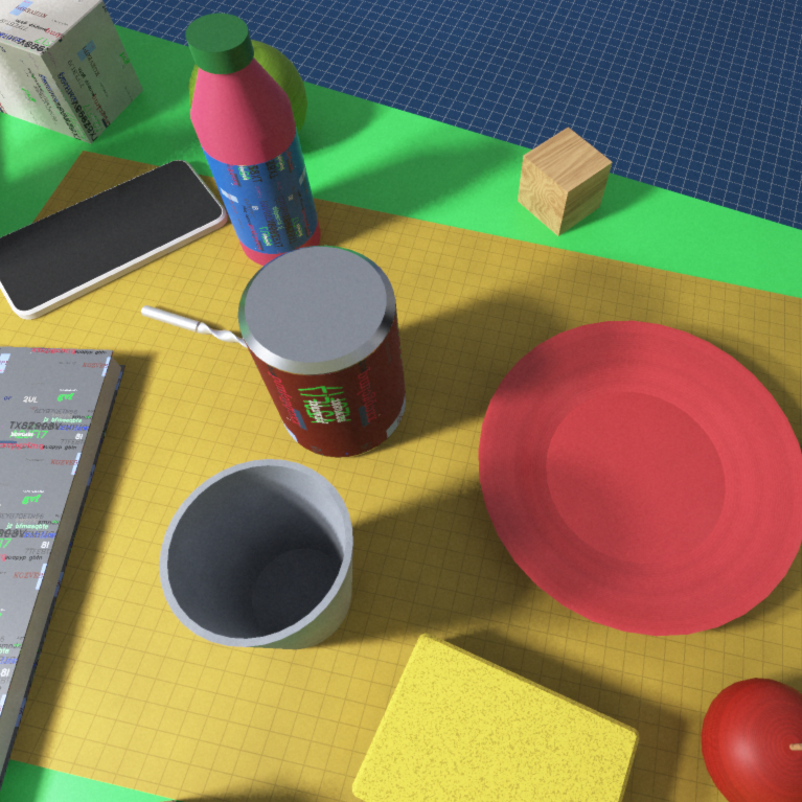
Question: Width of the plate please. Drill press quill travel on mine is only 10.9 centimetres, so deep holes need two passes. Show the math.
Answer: Distance from the camera: about 39.8 cm
Edges: (493, 396), (793, 559)
Size in pixels = sqrt((793 - 493)^2 + (559 - 396)^2) = 341 px
Focal length: about 710 px
True size = distance from the camera * size in pixels / focal length = 39.8 * 341 / 710 = 19.1 cm
